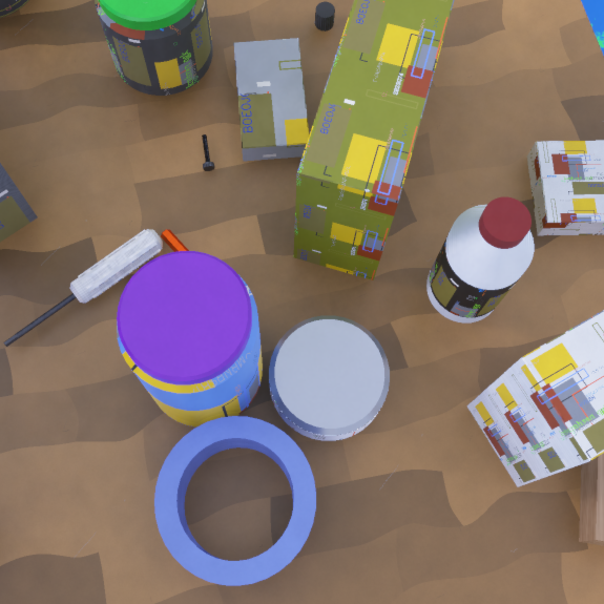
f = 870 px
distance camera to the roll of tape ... 56.6cm
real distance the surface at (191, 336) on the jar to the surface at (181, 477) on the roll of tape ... 12.6cm
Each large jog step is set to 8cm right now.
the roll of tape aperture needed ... 10.4cm
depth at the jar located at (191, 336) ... 49.4cm
